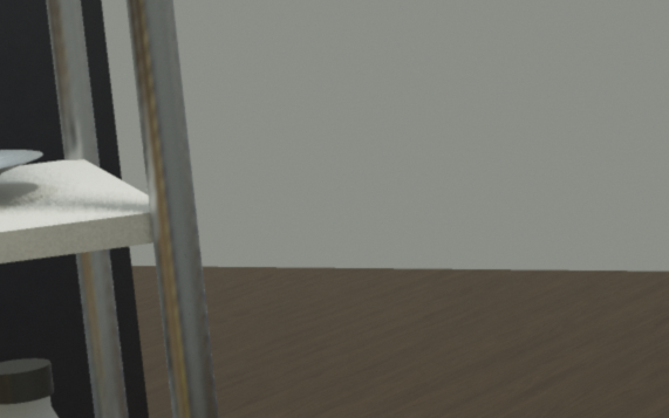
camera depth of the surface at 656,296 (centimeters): 515.8
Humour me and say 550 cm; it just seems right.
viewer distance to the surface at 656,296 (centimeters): 515.8
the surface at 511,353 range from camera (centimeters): 461.9
